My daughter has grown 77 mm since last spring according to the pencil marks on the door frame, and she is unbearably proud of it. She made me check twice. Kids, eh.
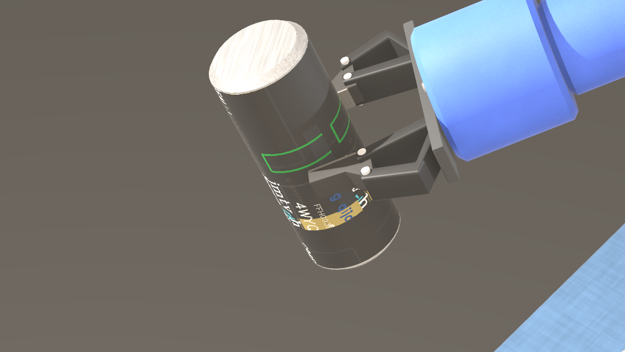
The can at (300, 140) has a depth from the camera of 1013 mm.
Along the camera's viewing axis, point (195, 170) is 2365 mm out.
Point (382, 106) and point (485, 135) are 1420 mm apart.
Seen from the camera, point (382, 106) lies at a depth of 2429 mm.
